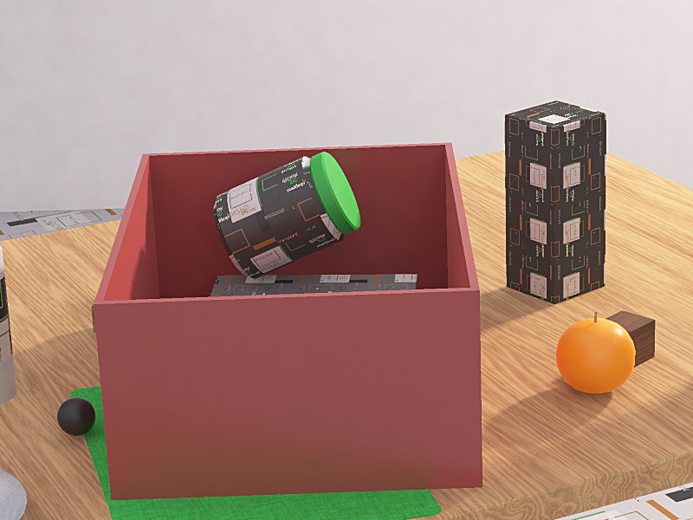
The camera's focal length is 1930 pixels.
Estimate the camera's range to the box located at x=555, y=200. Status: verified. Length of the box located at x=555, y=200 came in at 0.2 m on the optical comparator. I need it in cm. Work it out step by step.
Real size = 20.0 cm, as given
Edge pixels: (555, 100), (555, 303)
Size in the image = 303 - 100 = 203 px
Distance = focal length * real size / size in the image = 1930 * 20.0 / 203 = 190.1 cm
